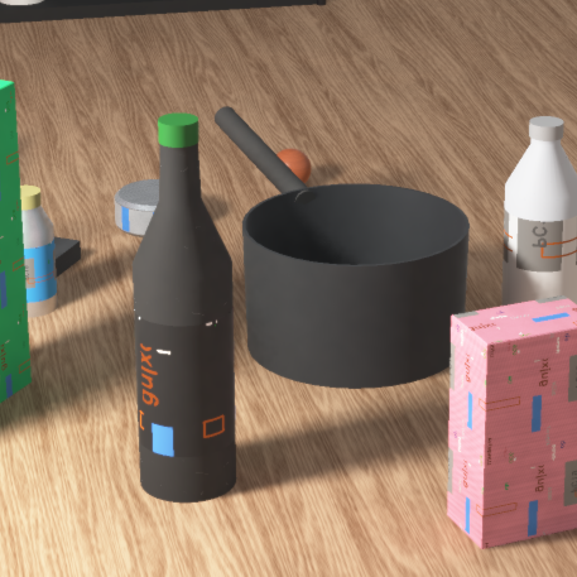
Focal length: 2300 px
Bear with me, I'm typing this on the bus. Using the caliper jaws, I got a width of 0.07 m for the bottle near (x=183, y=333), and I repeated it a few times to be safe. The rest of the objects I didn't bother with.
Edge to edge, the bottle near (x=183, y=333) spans 0.07 m.
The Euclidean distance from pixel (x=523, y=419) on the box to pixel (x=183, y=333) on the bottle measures 0.25 m.
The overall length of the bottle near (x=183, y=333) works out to 0.29 m.
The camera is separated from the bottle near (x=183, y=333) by 1.63 m.
